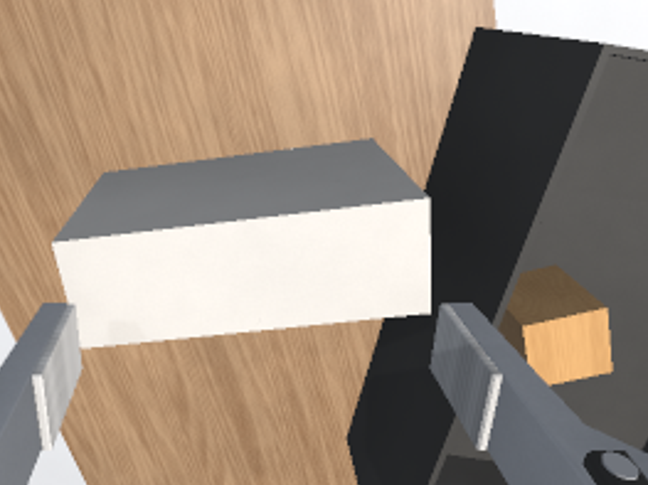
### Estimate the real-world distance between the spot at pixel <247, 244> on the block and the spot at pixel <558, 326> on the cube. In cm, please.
13 centimeters

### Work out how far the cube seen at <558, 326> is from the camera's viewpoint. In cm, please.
21 centimeters

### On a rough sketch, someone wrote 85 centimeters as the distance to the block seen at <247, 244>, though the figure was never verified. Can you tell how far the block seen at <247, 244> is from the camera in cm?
14 centimeters

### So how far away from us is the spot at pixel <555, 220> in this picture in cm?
22 centimeters

